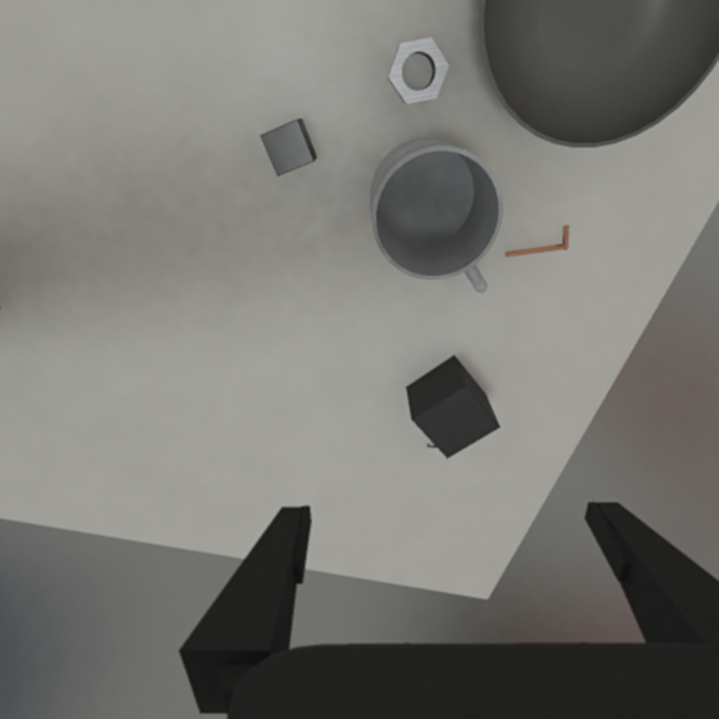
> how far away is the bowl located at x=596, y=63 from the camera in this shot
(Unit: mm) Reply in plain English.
The range from the camera to the bowl located at x=596, y=63 is 360 mm.
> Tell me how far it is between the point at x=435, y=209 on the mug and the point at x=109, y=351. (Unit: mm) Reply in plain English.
Between the point at x=435, y=209 on the mug and the point at x=109, y=351, the distance is 346 mm.
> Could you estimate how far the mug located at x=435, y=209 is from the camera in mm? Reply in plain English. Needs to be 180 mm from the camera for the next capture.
Relative to the camera, the mug located at x=435, y=209 sits at a depth of 411 mm.
